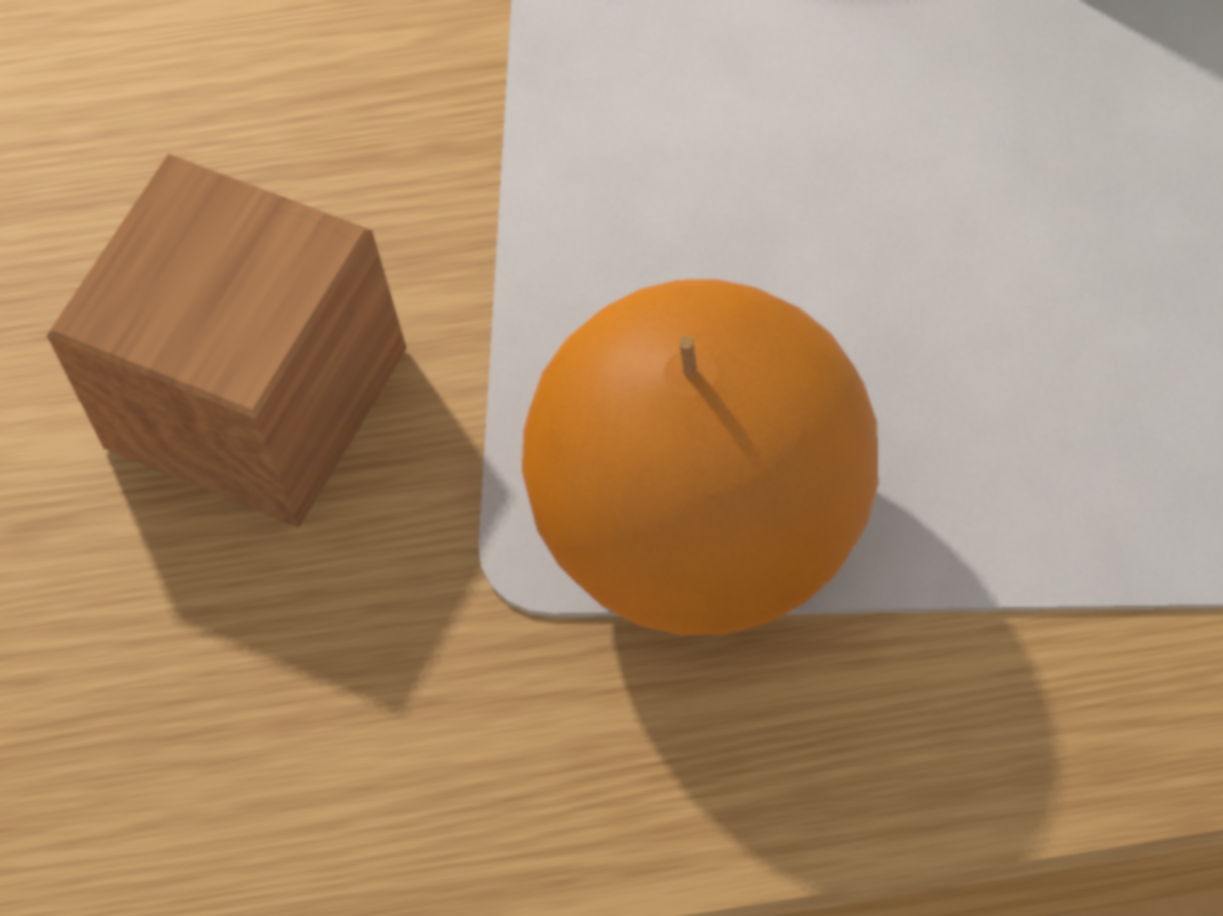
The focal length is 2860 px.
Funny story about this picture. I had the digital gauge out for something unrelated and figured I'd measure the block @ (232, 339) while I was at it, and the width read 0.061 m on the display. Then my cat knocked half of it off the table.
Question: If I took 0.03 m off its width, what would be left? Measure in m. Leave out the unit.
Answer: 0.031

